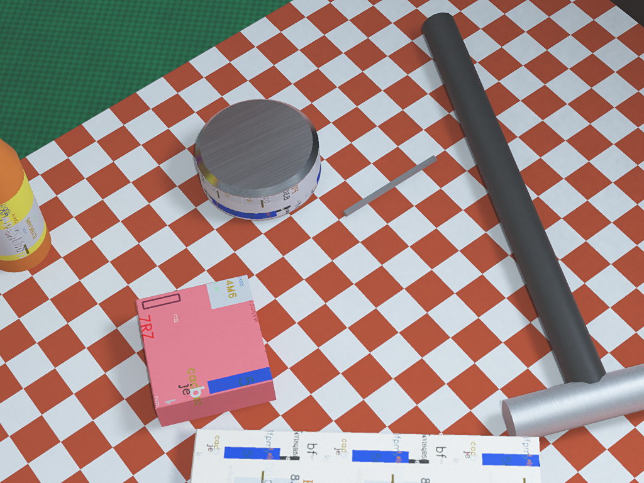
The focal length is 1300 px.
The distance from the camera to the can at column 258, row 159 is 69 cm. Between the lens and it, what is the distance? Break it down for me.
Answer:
Distance: about 69.0 cm (as stated)
No estimate is needed, so the answer is 69.0 cm.
